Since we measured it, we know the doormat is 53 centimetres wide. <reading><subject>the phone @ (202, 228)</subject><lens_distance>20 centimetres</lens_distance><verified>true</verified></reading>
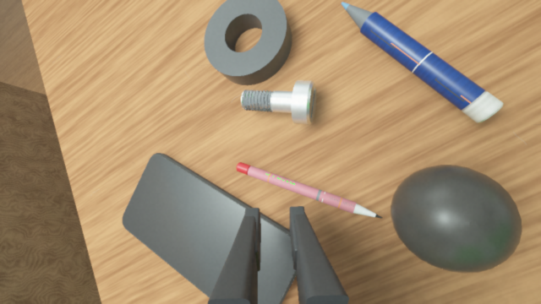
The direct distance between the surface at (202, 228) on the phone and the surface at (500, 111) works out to 22.9 centimetres.
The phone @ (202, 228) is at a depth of 20 centimetres.
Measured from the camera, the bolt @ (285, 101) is 17.5 centimetres away.
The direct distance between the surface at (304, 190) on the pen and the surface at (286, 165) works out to 2.7 centimetres.
